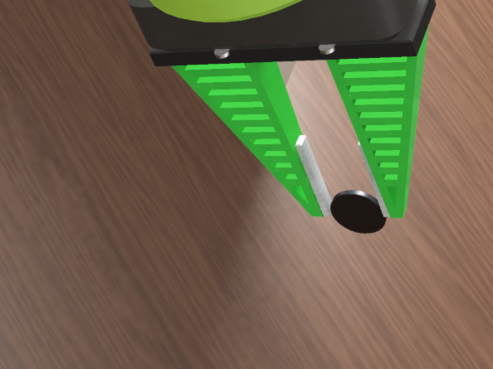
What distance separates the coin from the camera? 43.5 cm
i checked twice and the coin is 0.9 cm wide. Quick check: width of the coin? 0.9 cm
